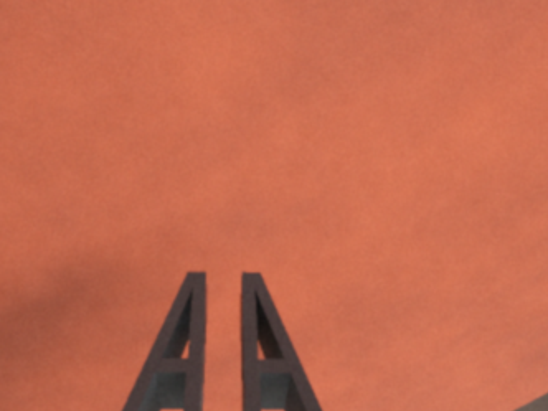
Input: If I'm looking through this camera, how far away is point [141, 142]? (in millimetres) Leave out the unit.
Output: 121
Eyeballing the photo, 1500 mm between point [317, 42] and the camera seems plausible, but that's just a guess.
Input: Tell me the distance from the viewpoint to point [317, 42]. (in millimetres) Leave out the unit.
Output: 117
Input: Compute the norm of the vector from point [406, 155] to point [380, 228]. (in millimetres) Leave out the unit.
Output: 33
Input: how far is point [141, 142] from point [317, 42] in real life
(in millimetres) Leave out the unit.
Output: 52
